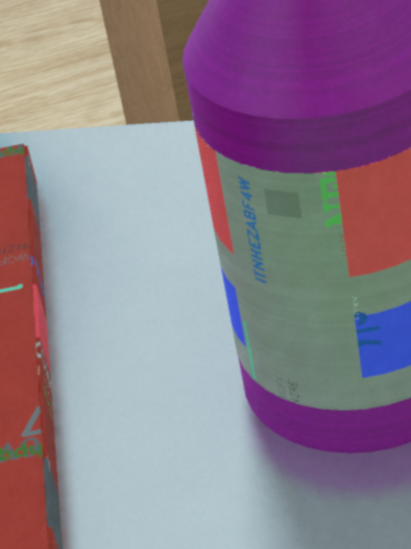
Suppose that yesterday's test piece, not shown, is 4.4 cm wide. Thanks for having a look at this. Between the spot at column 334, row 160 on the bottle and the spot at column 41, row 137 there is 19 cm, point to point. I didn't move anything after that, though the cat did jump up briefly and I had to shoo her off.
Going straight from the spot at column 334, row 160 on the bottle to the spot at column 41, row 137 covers 19 cm.
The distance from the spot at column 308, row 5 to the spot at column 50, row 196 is 17.2 cm.
